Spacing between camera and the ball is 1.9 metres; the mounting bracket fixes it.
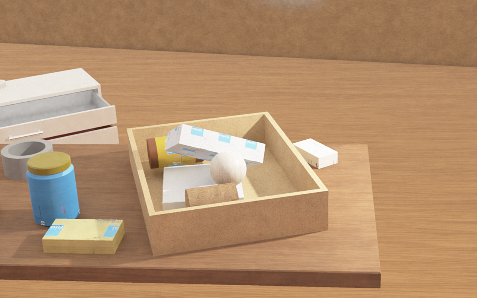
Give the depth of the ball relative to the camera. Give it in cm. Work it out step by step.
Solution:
Distance = 190.0 cm (from the question)
So the depth is 190.0 cm.
